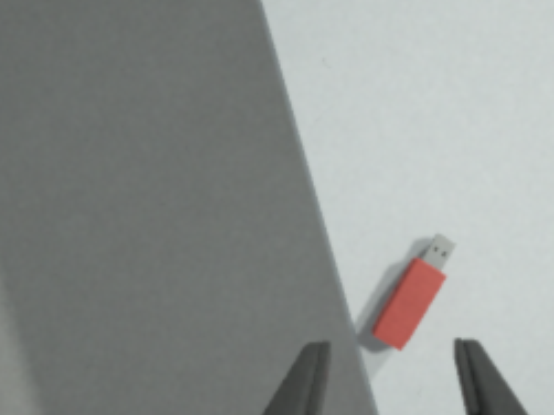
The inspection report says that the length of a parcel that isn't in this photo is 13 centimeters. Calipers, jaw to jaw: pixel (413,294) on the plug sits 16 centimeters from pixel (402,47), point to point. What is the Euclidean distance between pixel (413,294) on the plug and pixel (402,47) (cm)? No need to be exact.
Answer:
From what you told me, 16 centimeters.
